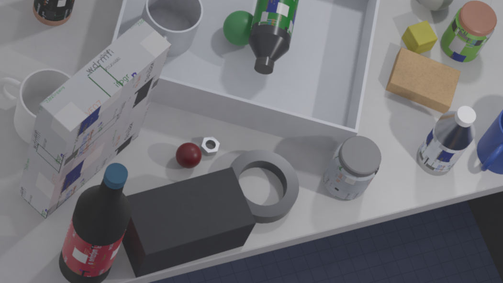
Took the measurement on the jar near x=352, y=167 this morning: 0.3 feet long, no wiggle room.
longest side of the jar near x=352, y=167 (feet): 0.3
